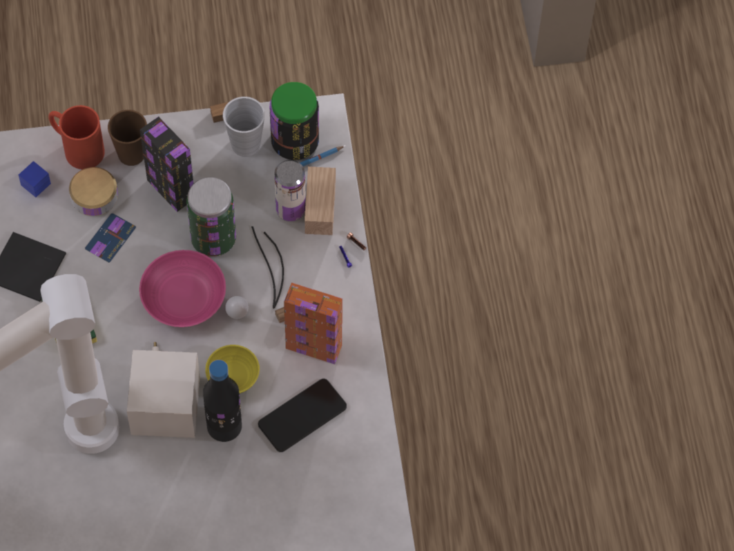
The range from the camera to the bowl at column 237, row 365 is 3.9 meters.
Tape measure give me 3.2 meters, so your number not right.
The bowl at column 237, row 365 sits 3.2 meters from the camera.
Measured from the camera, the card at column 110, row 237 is 3.3 meters away.
